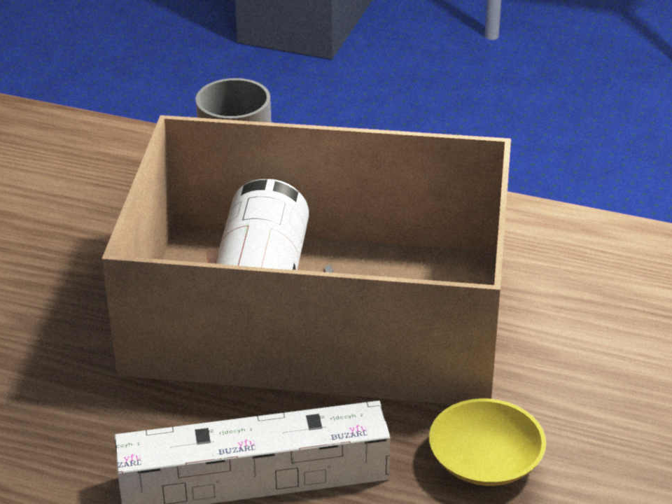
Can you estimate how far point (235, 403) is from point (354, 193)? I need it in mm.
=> 233 millimeters
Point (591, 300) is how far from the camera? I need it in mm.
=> 1274 millimeters
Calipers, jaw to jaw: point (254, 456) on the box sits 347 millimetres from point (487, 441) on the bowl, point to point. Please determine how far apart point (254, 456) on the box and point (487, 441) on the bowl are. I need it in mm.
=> 347 millimeters
